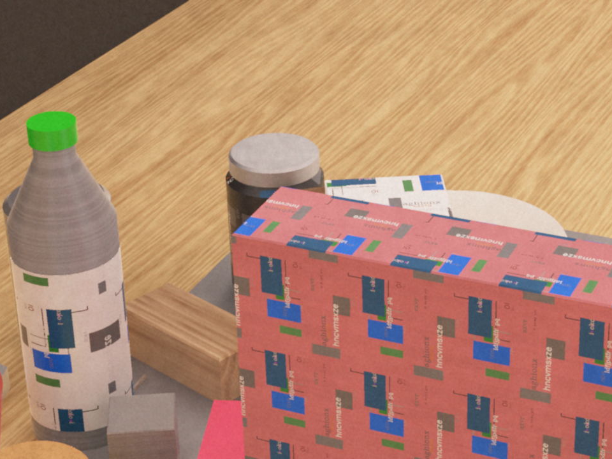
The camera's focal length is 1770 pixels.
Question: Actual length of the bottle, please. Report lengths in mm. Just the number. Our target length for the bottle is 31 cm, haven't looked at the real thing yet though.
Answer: 223

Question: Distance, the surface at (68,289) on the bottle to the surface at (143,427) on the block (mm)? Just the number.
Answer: 96

